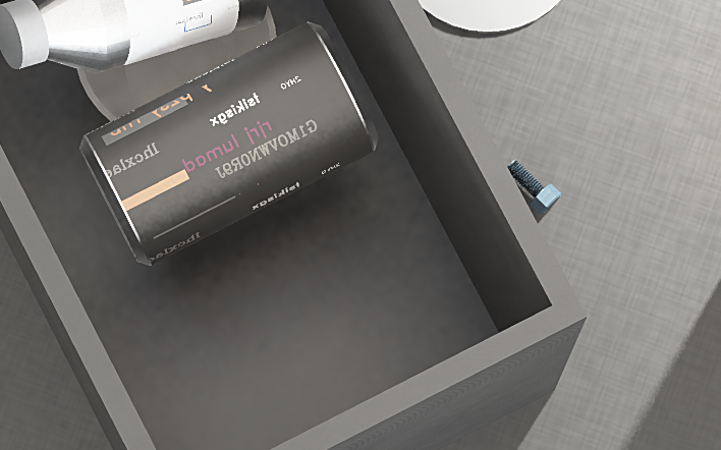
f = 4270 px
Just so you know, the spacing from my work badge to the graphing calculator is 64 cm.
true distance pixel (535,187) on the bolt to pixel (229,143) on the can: 21 cm.
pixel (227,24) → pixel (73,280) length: 17 cm.
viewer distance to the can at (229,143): 189 cm.
